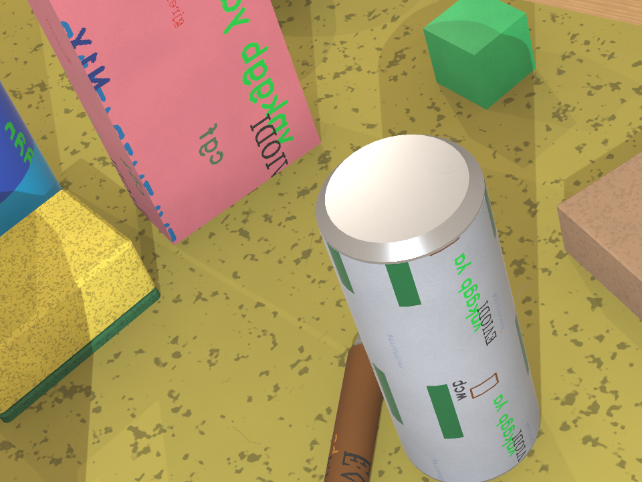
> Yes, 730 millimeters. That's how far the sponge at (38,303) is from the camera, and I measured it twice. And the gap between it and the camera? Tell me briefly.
730 millimeters.
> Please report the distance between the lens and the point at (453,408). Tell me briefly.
It's 592 millimeters away.
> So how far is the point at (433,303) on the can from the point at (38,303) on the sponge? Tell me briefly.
Straight line: 276 millimeters.
